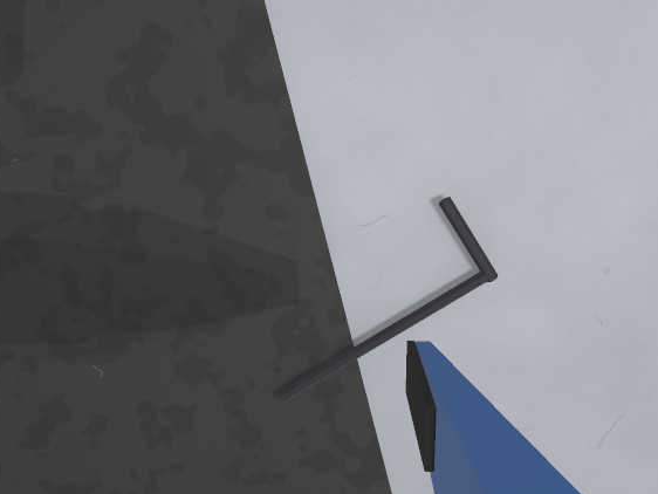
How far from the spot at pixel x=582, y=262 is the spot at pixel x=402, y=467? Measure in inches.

From the spot at pixel x=402, y=467 to the spot at pixel x=582, y=262 it is 3.5 in.

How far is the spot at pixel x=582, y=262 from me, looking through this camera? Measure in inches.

In camera coordinates, the spot at pixel x=582, y=262 has a depth of 6.9 in.

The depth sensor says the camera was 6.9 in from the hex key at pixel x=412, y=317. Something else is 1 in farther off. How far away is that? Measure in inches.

That comes to 7.9 in.

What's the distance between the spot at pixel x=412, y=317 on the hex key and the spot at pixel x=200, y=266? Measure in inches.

As the crow flies, the spot at pixel x=412, y=317 on the hex key to the spot at pixel x=200, y=266 is 2.6 in.

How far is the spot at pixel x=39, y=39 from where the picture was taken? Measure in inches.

The spot at pixel x=39, y=39 is at a depth of 6.2 in.

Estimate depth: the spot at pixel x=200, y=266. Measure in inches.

The spot at pixel x=200, y=266 has a depth from the camera of 6.9 in.

